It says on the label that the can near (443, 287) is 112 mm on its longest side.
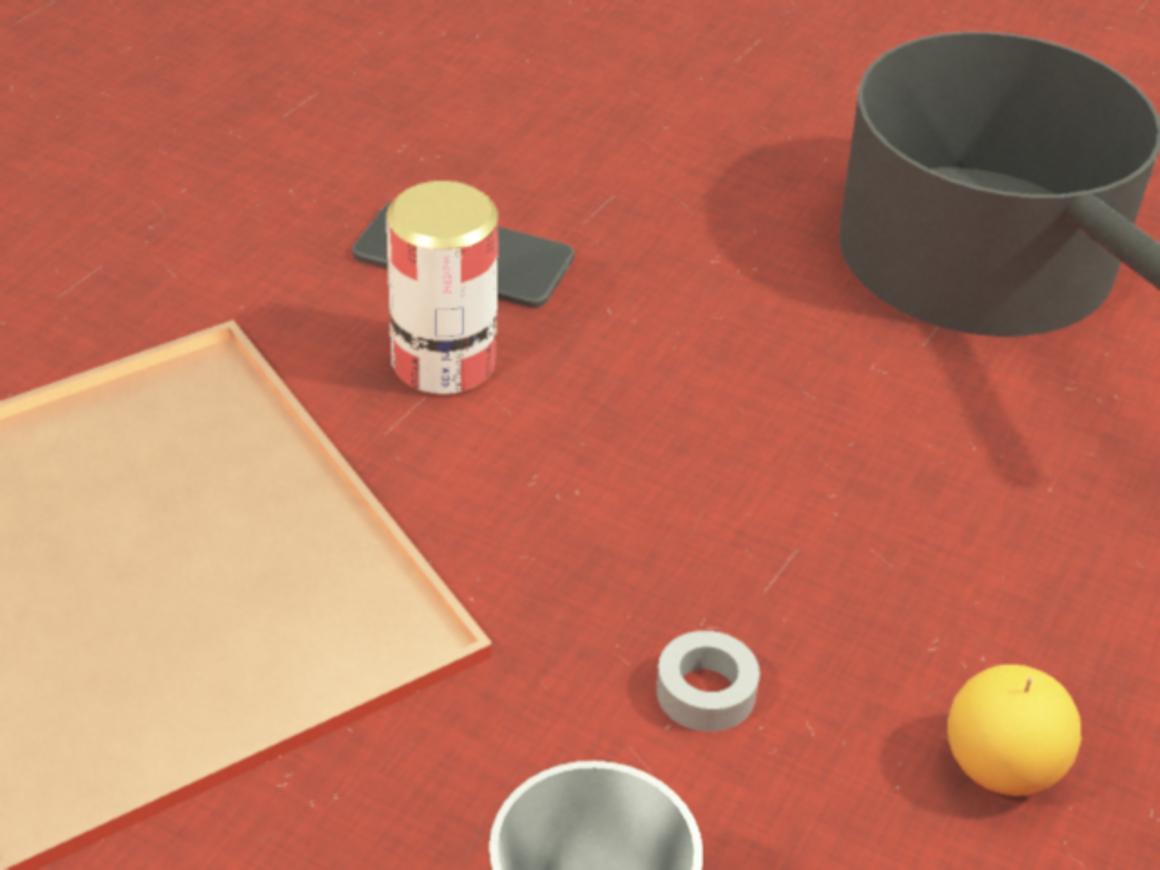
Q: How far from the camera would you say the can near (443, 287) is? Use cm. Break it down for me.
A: Real span ≈ 11.2 cm (from the question)
Opposite edges: (442, 182), (442, 394)
Span in the image = 394 - 182 = 212 px
Focal length ≈ 1840 px
Depth = focal length × real span / span in the image = 1840 × 11.2 / 212 = 97.2 cm
